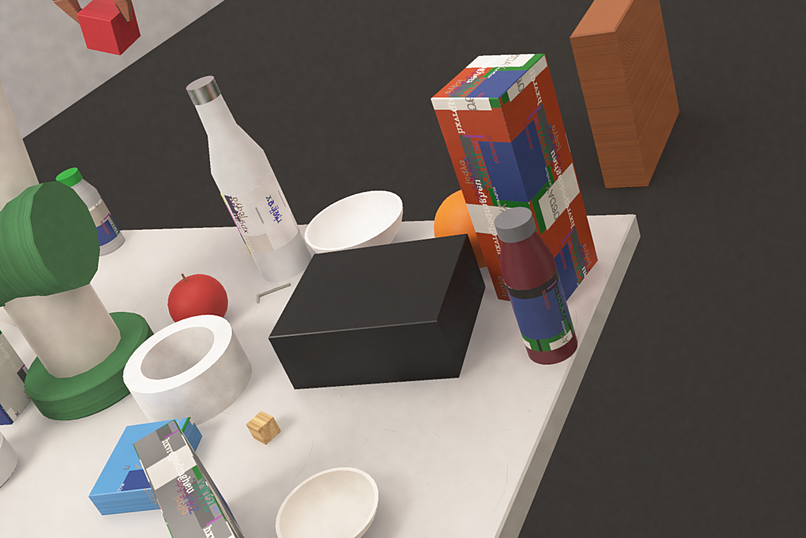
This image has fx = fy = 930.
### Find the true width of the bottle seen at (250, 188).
5.8 centimetres

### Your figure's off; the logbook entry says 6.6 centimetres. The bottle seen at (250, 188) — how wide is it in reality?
6.6 centimetres

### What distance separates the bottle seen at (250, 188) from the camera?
110.2 centimetres

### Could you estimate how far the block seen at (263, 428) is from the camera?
91.1 centimetres

